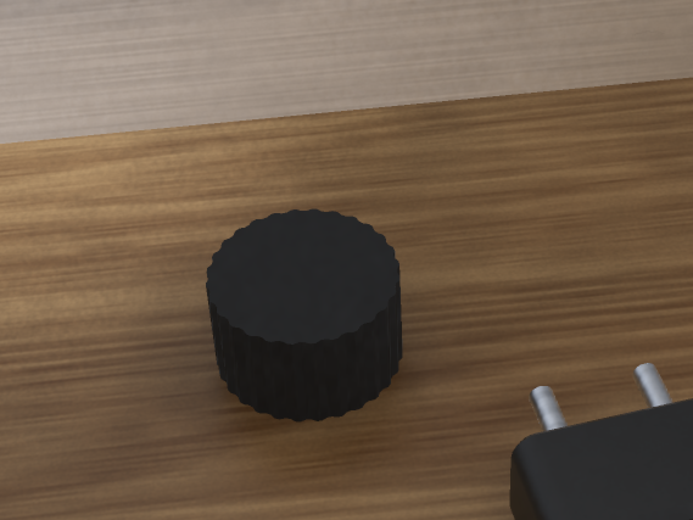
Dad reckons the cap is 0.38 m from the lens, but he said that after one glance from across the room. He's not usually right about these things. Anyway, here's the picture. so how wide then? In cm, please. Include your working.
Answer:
Distance ≈ 31.6 cm
Endpoints: (211, 318), (399, 312)
Apparent size = √((399 − 211)² + (318 − 312)²) = 188 px
Focal length ≈ 1790 px
Physical size = distance × apparent size ÷ focal length = 31.6 × 188 ÷ 1790 = 3.3 cm
